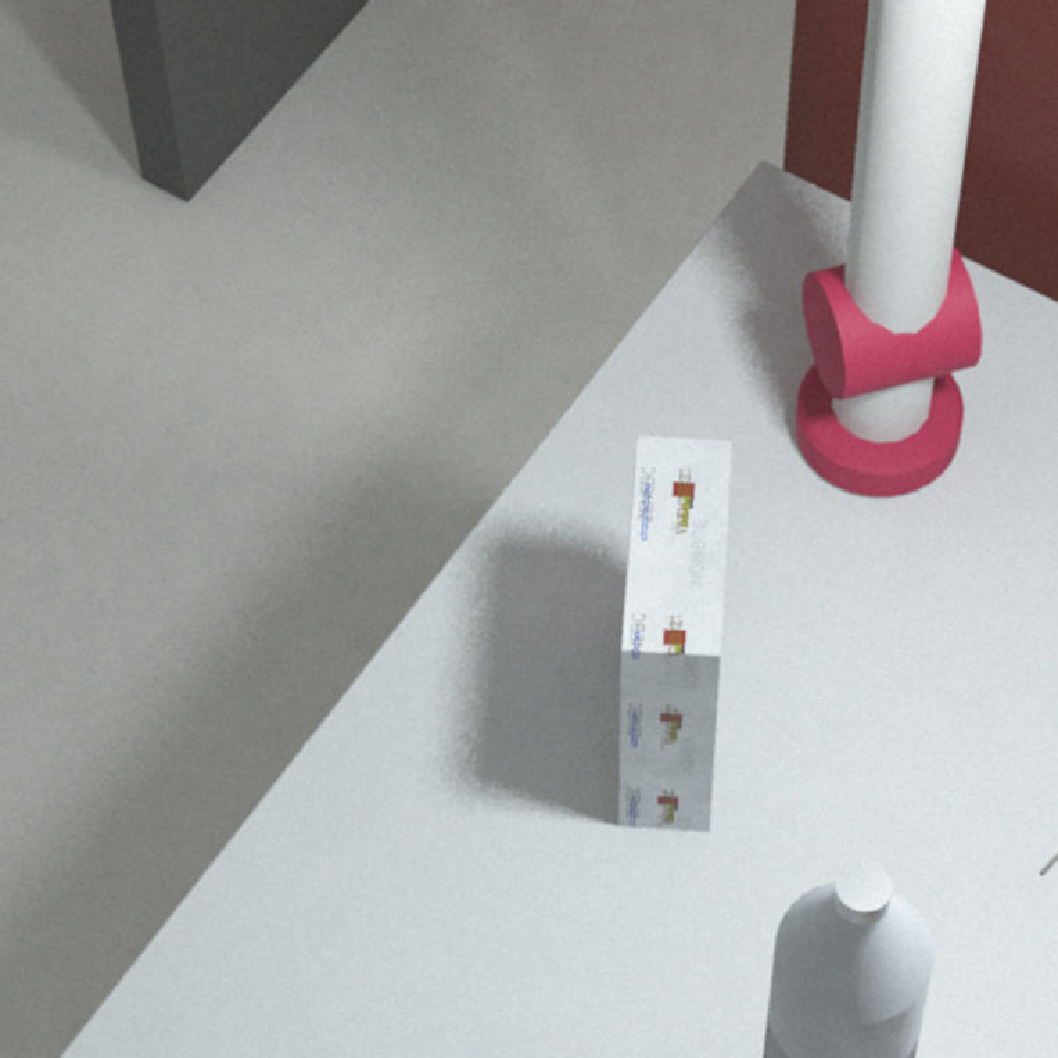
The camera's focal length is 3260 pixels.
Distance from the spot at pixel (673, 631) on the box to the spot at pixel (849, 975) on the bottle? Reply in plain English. Around 26 centimetres.
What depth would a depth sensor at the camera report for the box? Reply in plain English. Maybe 192 centimetres.
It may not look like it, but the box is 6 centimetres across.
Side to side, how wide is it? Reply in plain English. No need to estimate: it's 6 centimetres.
